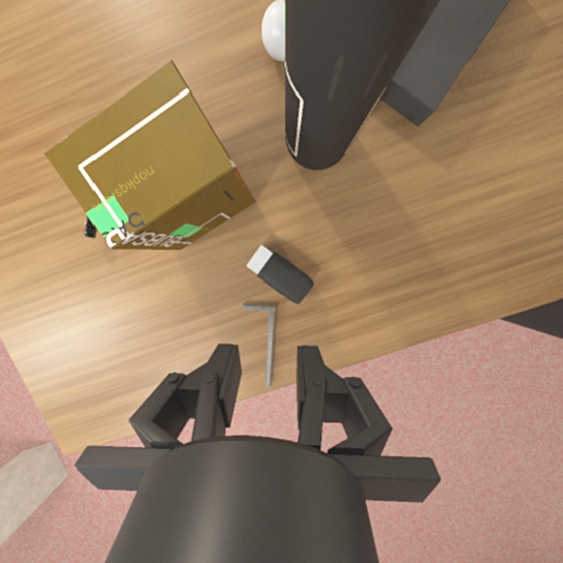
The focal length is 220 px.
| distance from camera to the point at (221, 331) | 21 centimetres. |
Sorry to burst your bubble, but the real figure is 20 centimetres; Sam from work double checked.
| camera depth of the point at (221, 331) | 20 centimetres. |
